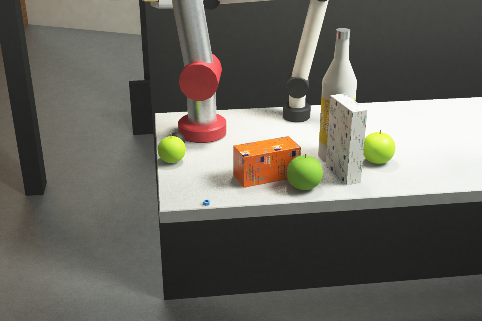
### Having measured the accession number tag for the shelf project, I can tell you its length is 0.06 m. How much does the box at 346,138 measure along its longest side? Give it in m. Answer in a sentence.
The true length of the box at 346,138, not its pixel size, is 0.18 m.

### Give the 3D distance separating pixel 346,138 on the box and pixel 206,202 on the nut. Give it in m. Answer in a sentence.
The vector from pixel 346,138 on the box to pixel 206,202 on the nut has a length of 0.32 m.

